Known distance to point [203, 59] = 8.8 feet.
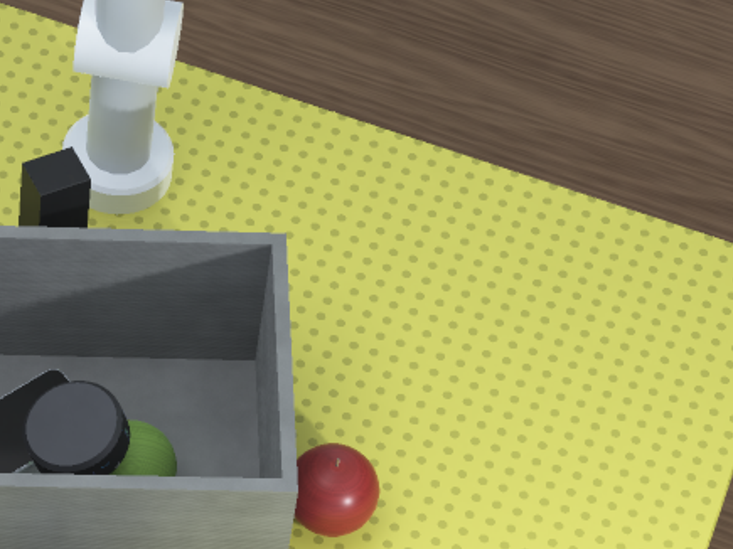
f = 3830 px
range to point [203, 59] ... 8.8 feet.
